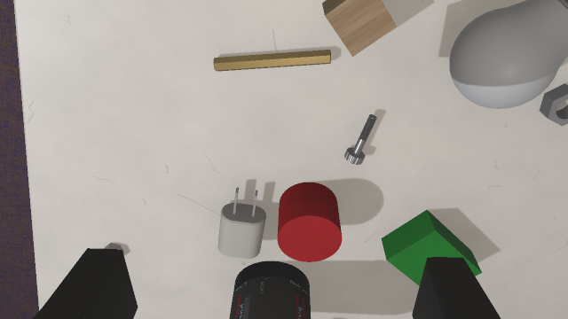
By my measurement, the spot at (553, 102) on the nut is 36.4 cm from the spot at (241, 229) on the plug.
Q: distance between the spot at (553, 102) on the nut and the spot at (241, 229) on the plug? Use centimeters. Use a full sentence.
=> Measured point to point, the spot at (553, 102) on the nut and the spot at (241, 229) on the plug are 36.4 cm apart.
